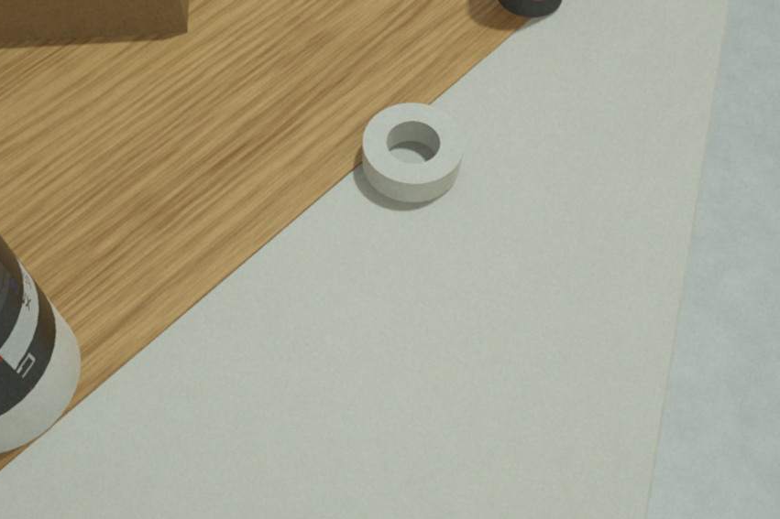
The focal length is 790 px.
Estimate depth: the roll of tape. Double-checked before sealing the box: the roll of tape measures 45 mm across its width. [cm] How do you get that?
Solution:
Physical span ≈ 4.5 cm (your figure)
Opposite edges: (362, 152), (462, 152)
Apparent span = 462 - 362 = 100 px
Depth = focal length · physical span / apparent span = 790 · 4.5 / 100 = 35.5 cm
